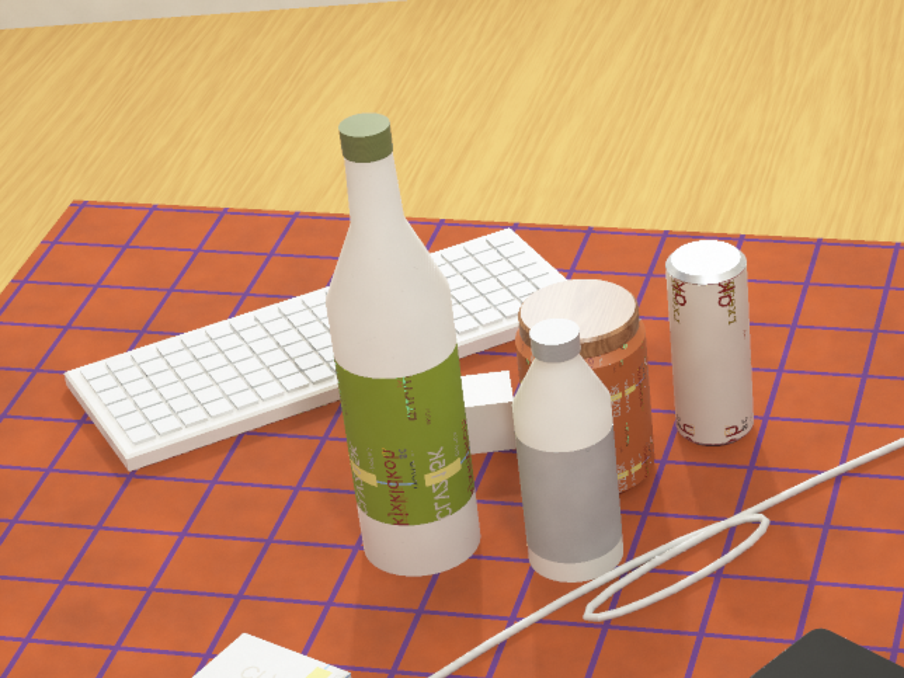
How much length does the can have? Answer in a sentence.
The overall length of the can works out to 0.14 m.
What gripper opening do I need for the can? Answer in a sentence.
Width-wise, the can comes in at 0.05 m.
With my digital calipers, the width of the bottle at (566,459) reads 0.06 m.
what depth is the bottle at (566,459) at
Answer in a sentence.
The scene depth at the bottle at (566,459) is 1.58 m.
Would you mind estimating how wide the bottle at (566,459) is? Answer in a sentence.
For the bottle at (566,459), the width is 0.06 m.
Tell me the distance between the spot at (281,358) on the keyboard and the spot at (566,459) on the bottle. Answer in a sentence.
The direct distance between the spot at (281,358) on the keyboard and the spot at (566,459) on the bottle works out to 0.35 m.
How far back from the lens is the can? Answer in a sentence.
The distance between the lens and the can is 1.7 m.
